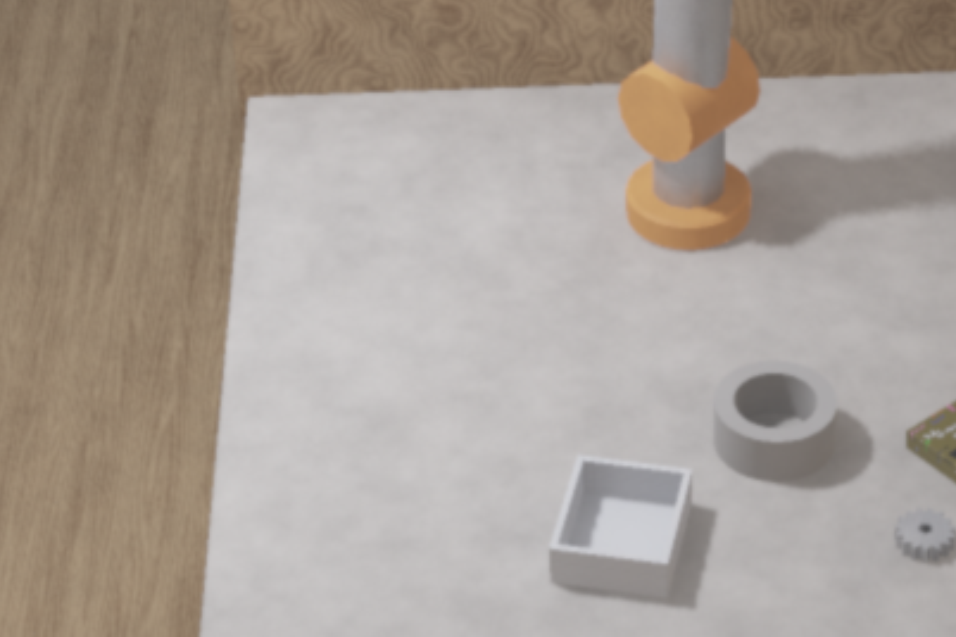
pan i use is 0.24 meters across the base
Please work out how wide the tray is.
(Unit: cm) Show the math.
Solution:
Distance from the camera ≈ 252.8 cm
Edges: (558, 517), (683, 534)
Apparent span = √((683 - 558)² + (534 - 517)²) = 126 px
Focal length ≈ 2930 px
Physical span = distance from the camera × apparent span / focal length = 252.8 × 126 / 2930 = 10.9 cm
